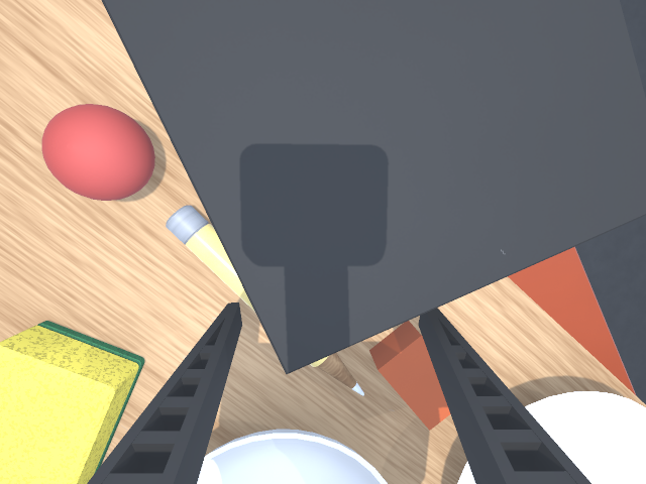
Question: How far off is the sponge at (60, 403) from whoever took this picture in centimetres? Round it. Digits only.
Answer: 15

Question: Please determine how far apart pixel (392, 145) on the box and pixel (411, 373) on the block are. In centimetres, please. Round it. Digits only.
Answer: 13

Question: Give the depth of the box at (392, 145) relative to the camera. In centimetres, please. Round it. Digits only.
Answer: 9

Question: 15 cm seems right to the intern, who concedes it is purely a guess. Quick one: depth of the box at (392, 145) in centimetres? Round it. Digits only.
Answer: 9

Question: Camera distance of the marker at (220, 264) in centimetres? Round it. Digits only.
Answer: 17

